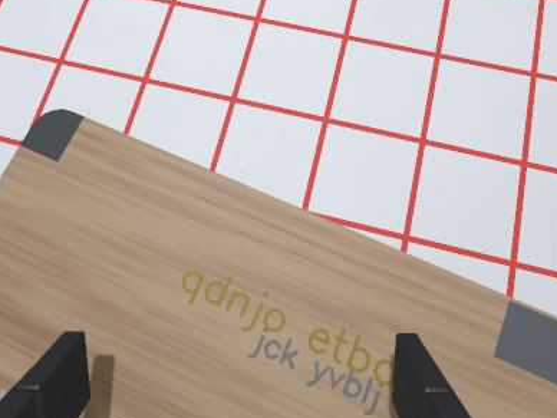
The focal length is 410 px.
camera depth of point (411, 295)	14 centimeters
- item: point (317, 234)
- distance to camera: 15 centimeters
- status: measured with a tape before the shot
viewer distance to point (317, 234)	15 centimeters
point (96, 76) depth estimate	16 centimeters
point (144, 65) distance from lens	16 centimeters
